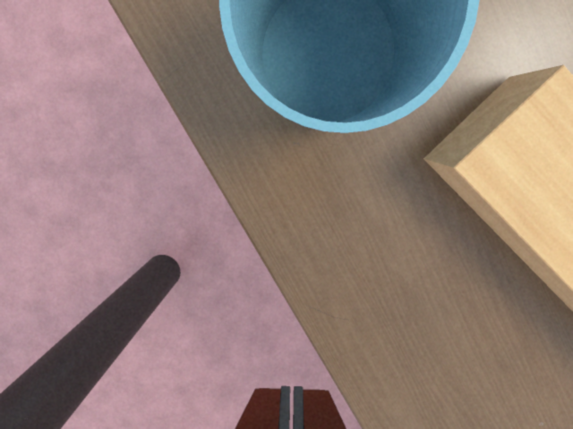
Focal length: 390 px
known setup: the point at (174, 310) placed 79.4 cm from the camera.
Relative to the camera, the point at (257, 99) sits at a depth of 16.4 cm.
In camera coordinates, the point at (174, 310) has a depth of 79.4 cm.
